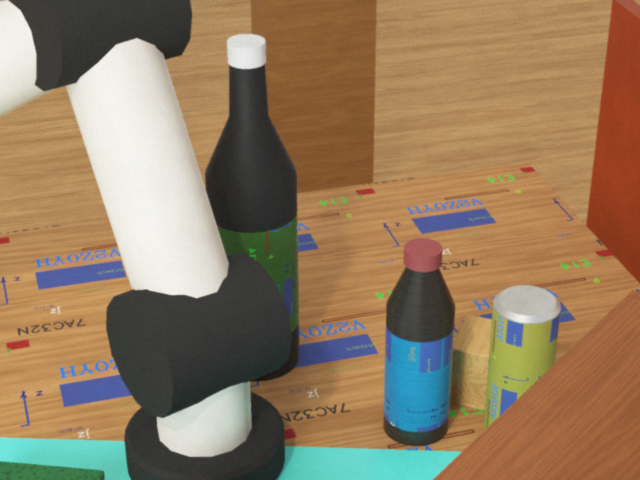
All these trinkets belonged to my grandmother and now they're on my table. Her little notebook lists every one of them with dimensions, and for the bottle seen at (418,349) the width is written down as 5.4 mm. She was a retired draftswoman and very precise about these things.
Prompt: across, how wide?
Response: 5.4 mm can't be right. It looks like about 5.4 cm.

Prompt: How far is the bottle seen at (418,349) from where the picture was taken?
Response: 106.2 cm.

